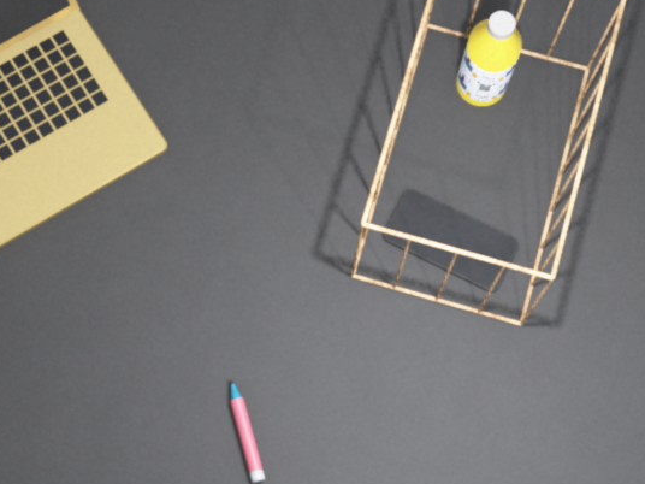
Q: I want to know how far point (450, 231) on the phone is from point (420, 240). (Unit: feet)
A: 0.7 feet.
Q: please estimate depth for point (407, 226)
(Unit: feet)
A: 5.7 feet.
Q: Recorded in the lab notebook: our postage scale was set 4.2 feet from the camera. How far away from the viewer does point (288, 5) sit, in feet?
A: 6 feet.
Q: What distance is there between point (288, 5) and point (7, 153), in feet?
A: 1.3 feet.
